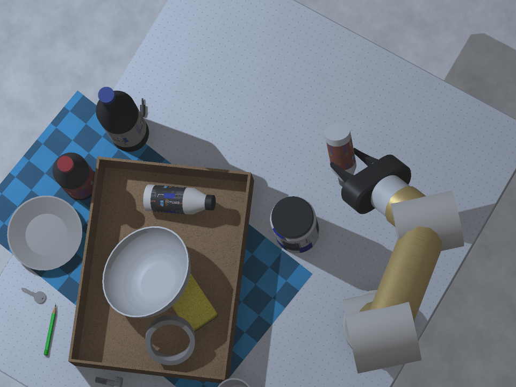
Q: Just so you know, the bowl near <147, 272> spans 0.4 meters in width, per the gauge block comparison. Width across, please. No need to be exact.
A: 0.4 meters
